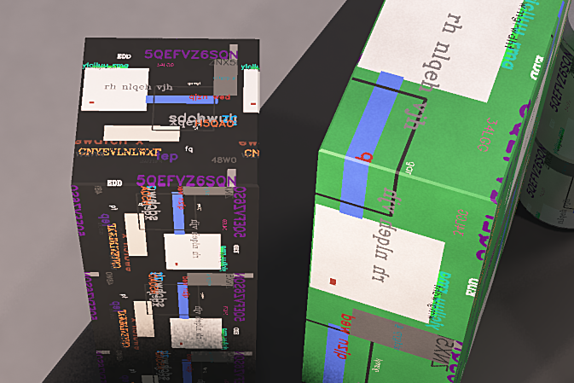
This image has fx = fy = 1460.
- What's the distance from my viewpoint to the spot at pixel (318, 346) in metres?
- 0.628 metres.
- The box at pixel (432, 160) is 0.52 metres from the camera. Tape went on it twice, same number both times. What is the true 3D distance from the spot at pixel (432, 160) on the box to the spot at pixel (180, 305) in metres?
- 0.129 metres.
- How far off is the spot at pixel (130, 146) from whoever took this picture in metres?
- 0.532 metres.
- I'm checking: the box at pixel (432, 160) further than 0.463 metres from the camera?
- Yes.
